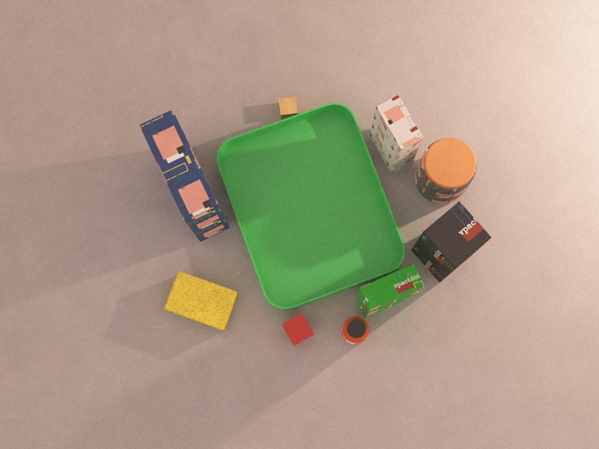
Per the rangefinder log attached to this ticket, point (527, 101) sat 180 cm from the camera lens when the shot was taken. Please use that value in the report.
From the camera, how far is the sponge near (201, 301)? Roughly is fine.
171 cm
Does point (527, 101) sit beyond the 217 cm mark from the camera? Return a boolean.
False
